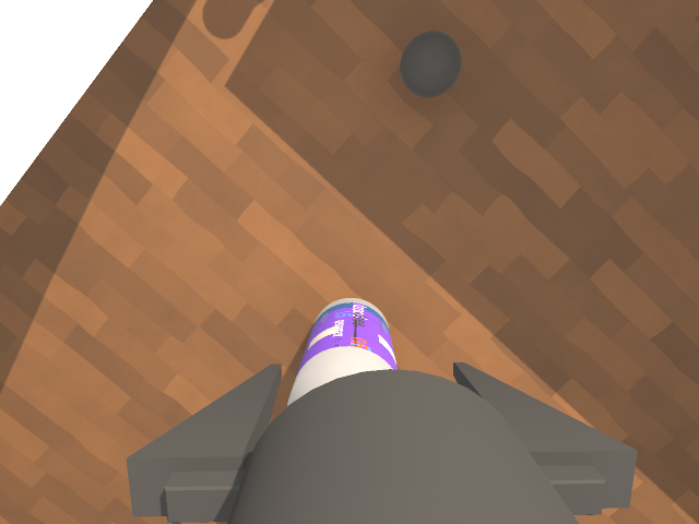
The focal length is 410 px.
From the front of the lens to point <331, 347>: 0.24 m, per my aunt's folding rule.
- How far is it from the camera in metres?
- 0.24 m.
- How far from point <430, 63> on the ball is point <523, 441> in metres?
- 0.247 m.
